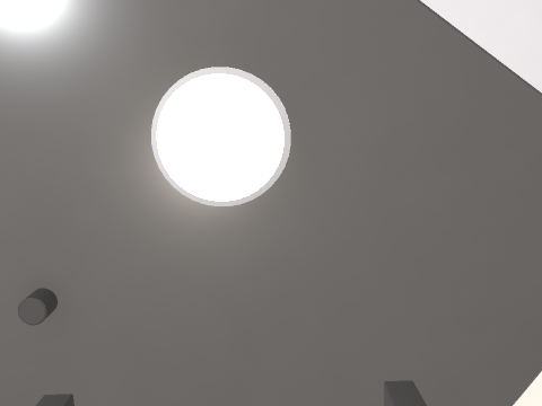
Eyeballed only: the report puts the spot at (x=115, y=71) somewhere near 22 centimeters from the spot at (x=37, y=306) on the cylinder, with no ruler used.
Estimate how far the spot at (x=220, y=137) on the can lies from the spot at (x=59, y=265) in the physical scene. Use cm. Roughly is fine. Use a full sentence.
The Euclidean distance from the spot at (x=220, y=137) on the can to the spot at (x=59, y=265) measures 15 centimeters.

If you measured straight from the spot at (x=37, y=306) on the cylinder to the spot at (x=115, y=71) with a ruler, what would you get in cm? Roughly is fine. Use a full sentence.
The Euclidean distance from the spot at (x=37, y=306) on the cylinder to the spot at (x=115, y=71) measures 16 centimeters.

